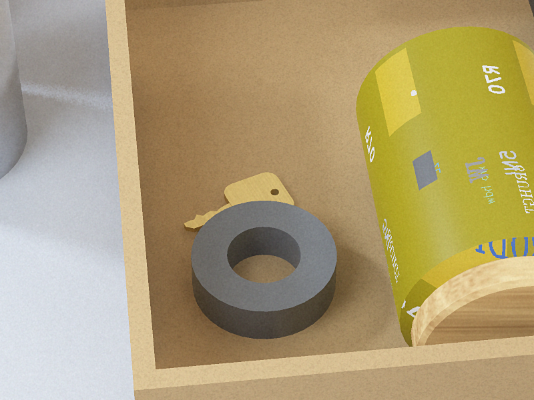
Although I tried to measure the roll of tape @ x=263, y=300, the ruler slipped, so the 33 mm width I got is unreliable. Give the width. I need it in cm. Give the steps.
Depth ≈ 74.3 cm
Edges: (191, 270), (336, 270)
Span in the image = 336 - 191 = 145 px
Focal length ≈ 1730 px
Physical span = depth * span in the image / focal length = 74.3 * 145 / 1730 = 6.2 cm
